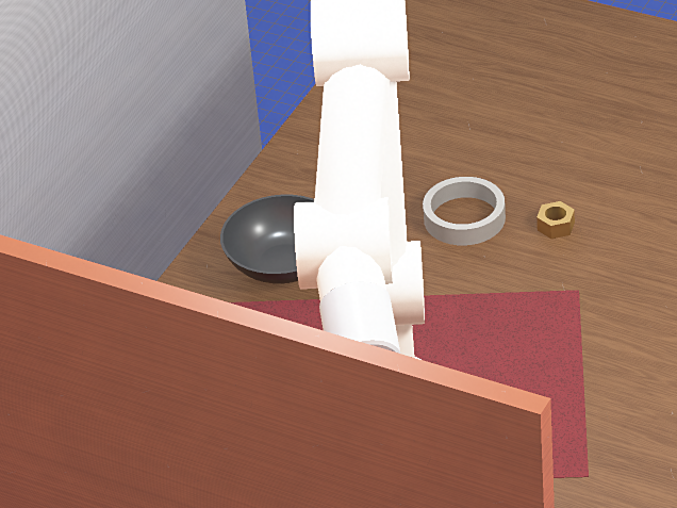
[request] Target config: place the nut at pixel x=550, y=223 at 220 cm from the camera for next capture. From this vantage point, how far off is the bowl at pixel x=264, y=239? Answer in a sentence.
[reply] The depth of the bowl at pixel x=264, y=239 is 336 cm.
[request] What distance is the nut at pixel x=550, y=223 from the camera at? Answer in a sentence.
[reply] The nut at pixel x=550, y=223 is at a depth of 333 cm.
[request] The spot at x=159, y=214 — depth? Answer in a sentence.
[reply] Seen from the camera, the spot at x=159, y=214 lies at a depth of 391 cm.
